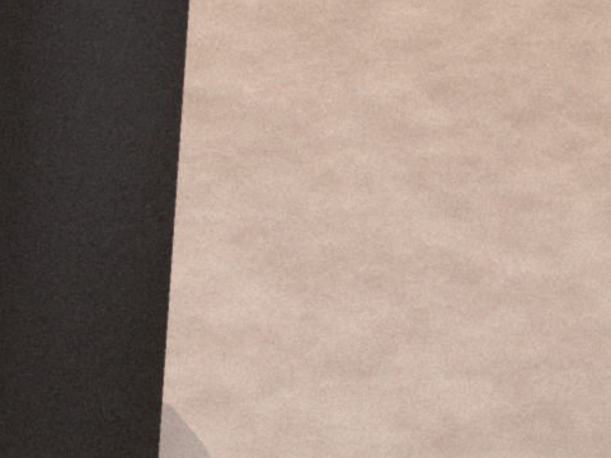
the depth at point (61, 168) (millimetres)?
981 mm

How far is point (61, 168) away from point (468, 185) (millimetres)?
2271 mm

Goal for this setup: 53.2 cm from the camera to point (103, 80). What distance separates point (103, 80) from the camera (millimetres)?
966 mm

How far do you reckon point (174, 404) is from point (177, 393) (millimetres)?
15 mm

